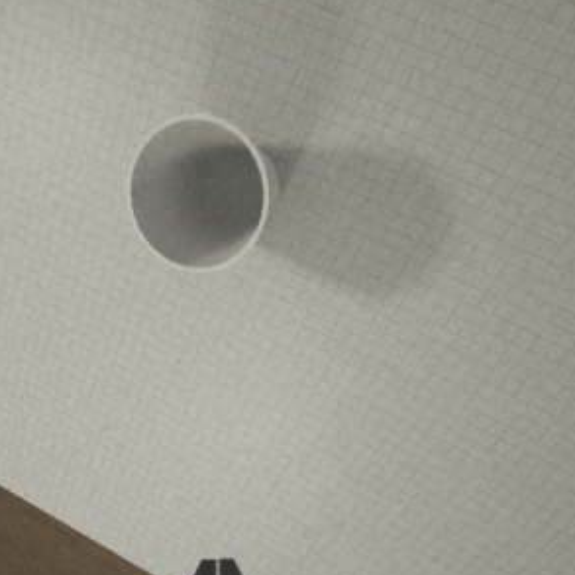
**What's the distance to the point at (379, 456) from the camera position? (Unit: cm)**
43.1

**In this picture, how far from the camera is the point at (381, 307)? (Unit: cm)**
40.5

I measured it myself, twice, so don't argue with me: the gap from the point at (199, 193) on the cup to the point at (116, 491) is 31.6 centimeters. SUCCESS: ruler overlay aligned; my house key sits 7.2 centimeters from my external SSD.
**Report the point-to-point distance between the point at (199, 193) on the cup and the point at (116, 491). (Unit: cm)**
31.6

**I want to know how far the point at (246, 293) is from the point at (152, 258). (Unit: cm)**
8.6

